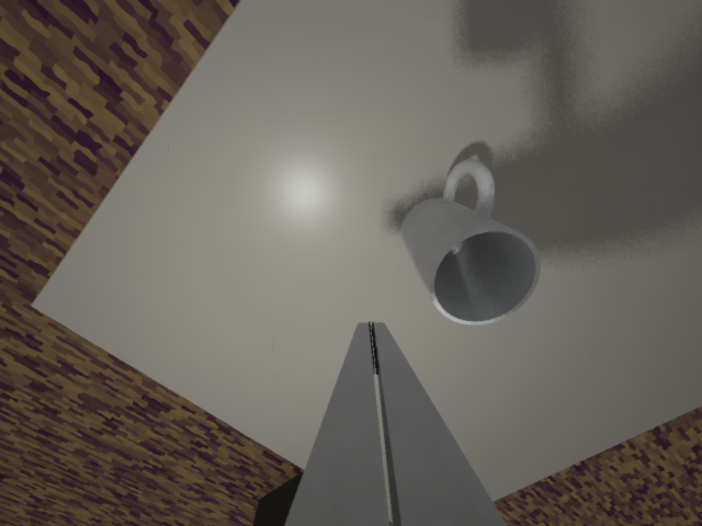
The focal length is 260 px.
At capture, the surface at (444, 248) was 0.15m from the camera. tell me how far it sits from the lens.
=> 0.15m
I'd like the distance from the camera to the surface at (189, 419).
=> about 1.43m
